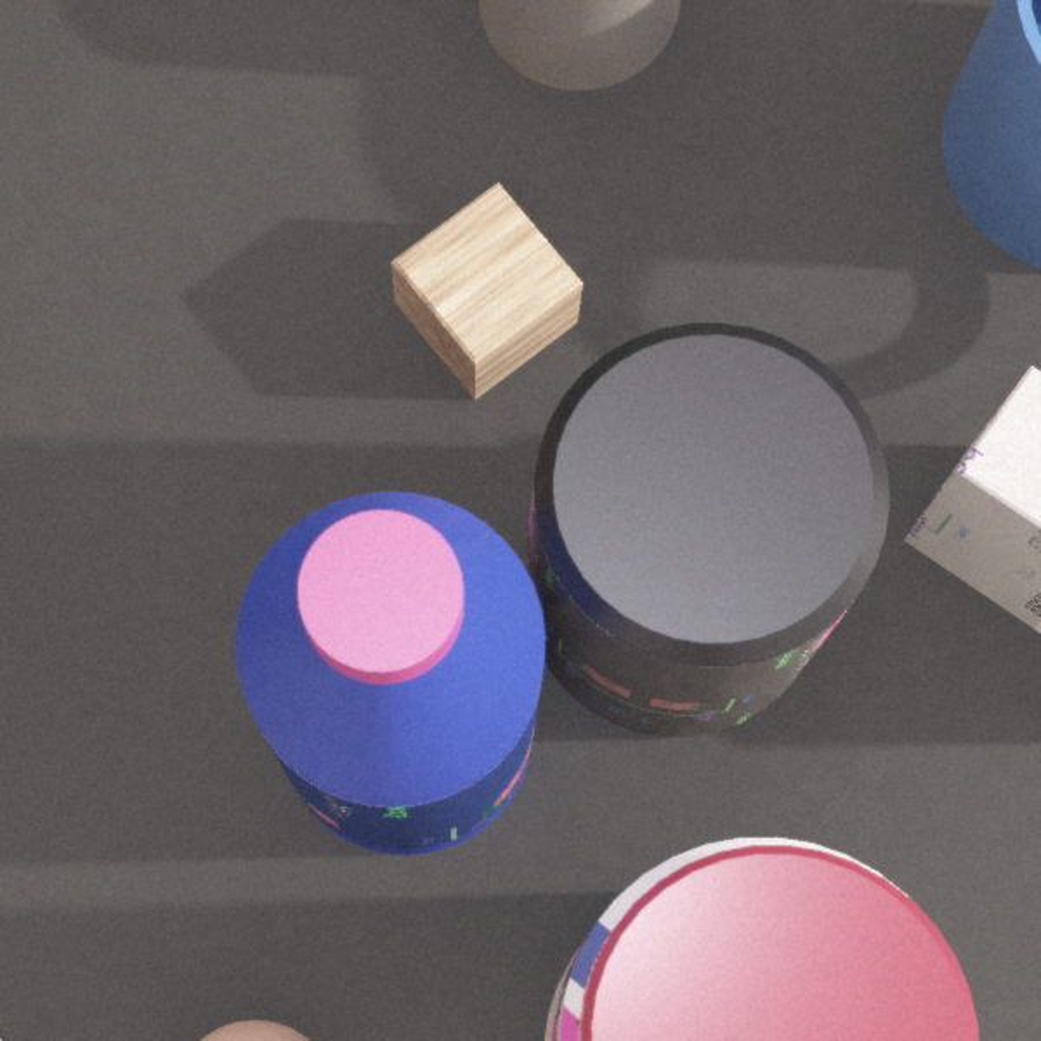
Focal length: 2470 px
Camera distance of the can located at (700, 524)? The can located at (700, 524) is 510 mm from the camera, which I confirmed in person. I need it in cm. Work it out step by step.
Depth = 51.0 cm (as stated)
So the depth is 51.0 cm.
